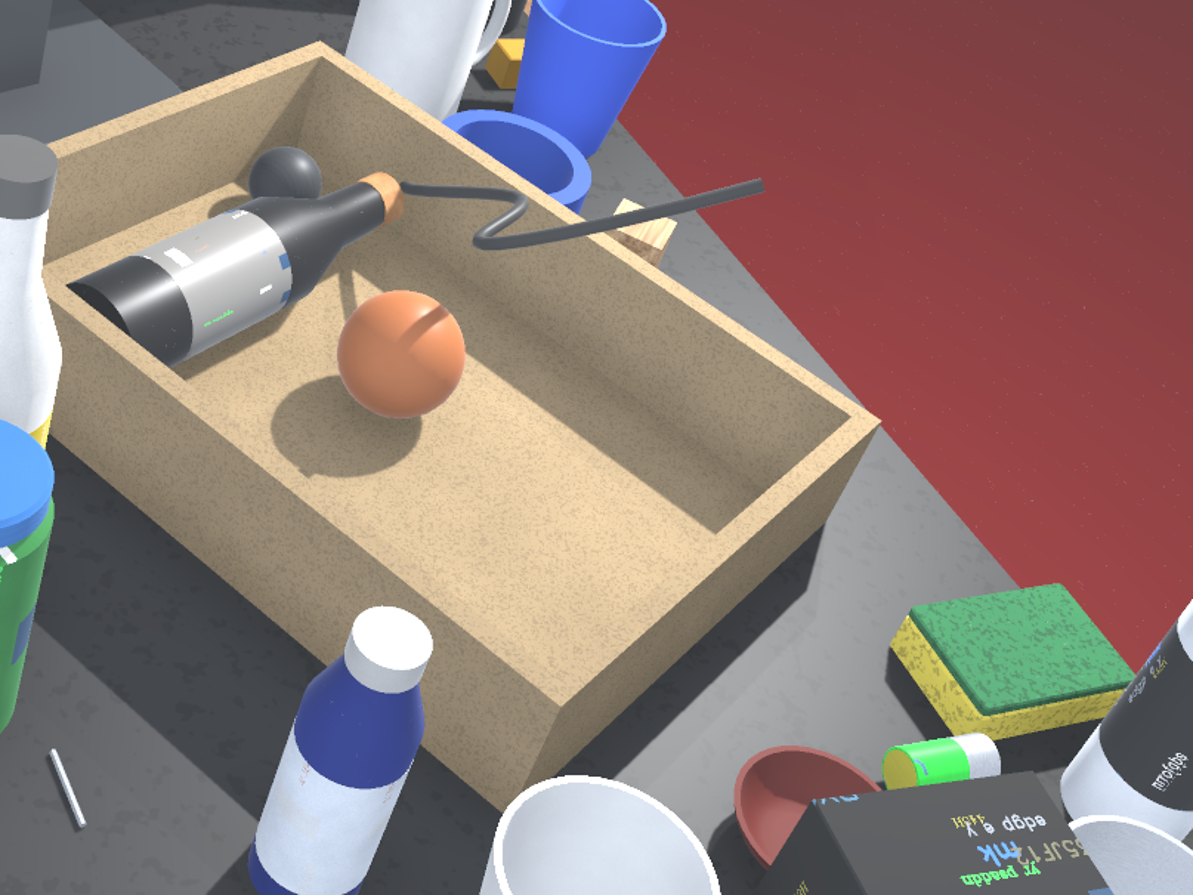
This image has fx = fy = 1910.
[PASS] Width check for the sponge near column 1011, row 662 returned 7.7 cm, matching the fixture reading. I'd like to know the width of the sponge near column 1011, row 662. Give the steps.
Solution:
Physical span = 7.7 cm, as given
No estimate is needed, so the answer is 7.7 cm.
